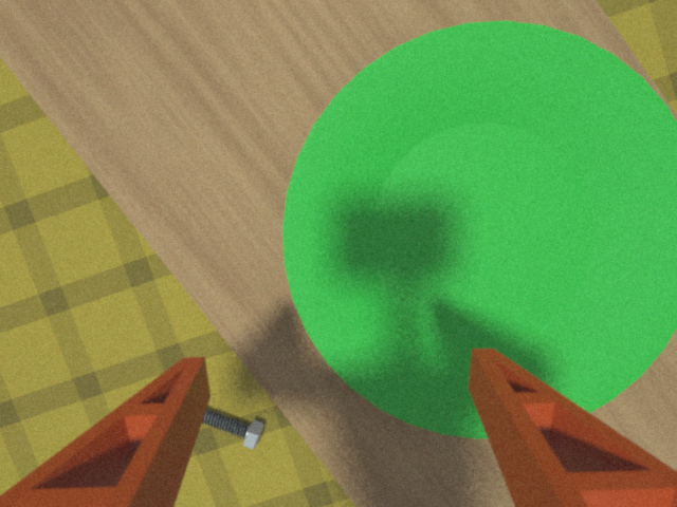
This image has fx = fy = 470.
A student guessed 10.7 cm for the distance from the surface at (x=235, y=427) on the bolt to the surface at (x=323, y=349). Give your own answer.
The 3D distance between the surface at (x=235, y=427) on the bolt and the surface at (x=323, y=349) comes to 6.2 cm.
